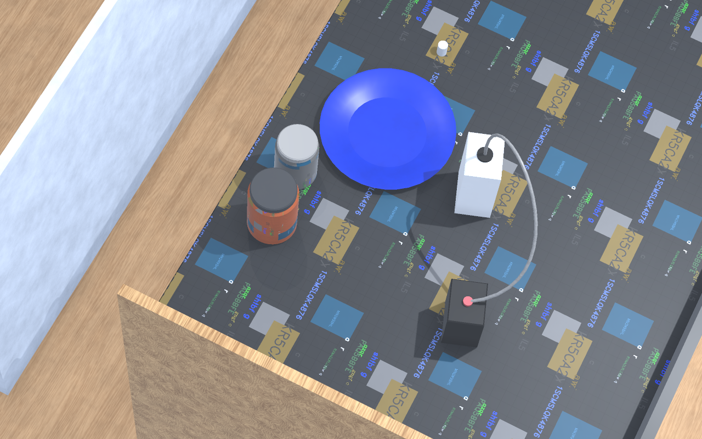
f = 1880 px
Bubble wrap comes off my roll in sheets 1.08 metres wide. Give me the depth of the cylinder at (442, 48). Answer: The distance from the camera to the cylinder at (442, 48) is 3.51 metres.
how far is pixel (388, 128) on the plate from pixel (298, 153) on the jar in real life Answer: As the crow flies, pixel (298, 153) on the jar to pixel (388, 128) on the plate is 0.23 metres.
